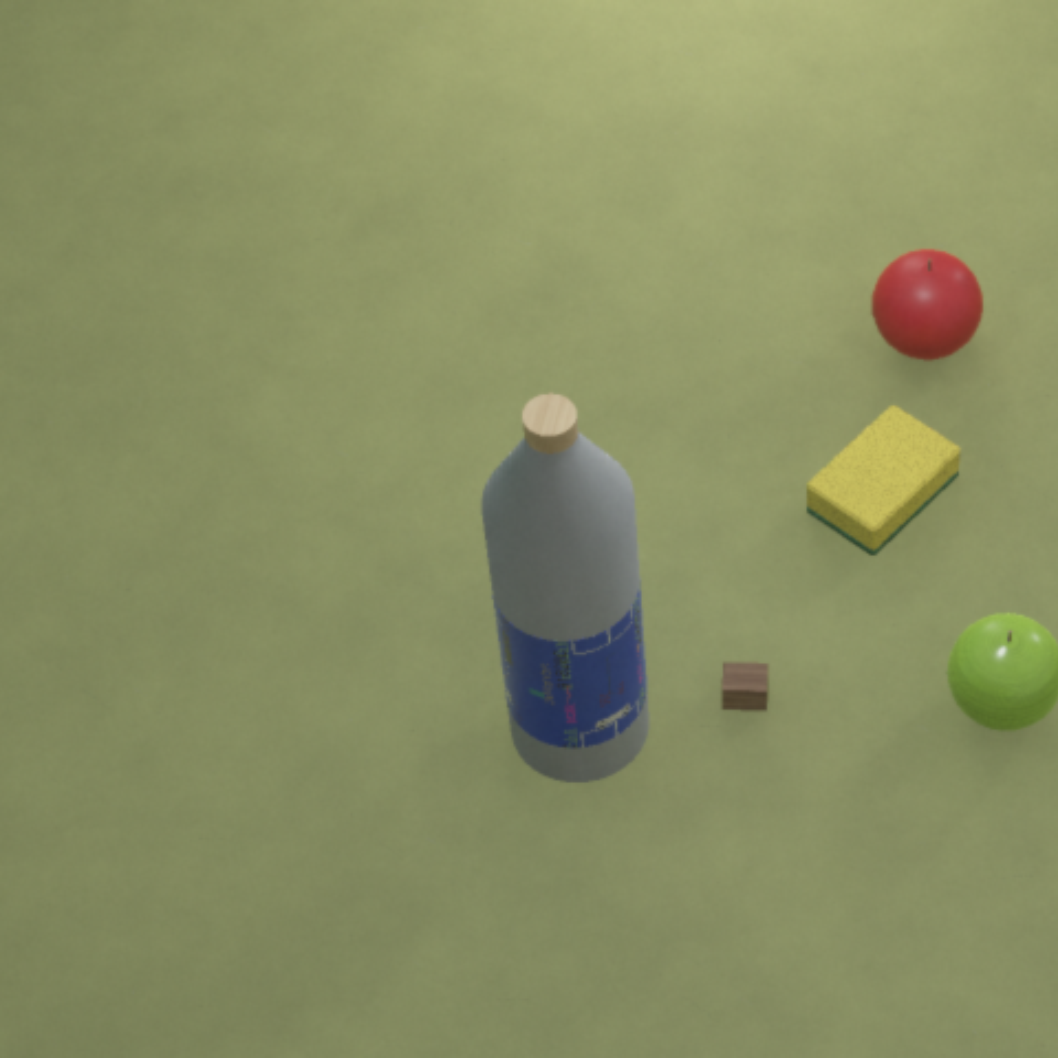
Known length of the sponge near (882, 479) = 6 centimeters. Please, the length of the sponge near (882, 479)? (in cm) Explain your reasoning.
Physical size ~ 6.0 cm (your figure)
There's nothing to calculate: the length is 6.0 cm.
